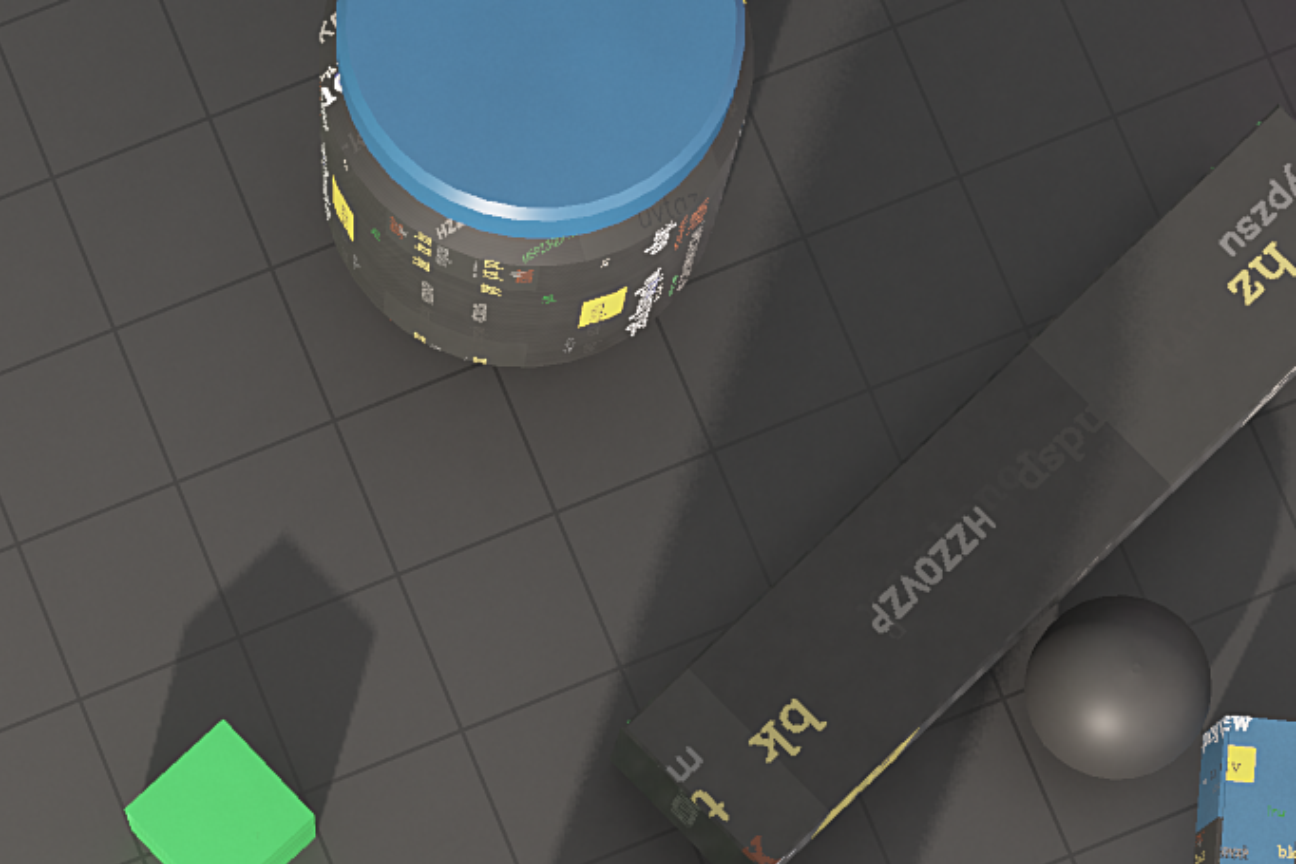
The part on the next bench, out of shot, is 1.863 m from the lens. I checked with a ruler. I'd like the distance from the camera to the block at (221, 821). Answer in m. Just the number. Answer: 0.816
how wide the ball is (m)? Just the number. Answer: 0.039
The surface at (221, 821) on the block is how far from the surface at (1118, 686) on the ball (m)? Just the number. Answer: 0.192
